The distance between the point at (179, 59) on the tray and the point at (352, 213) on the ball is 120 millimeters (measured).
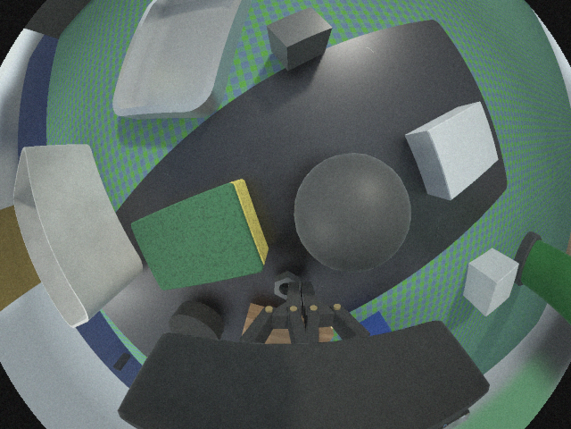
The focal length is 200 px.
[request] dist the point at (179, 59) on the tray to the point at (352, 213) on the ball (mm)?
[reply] 120 millimeters
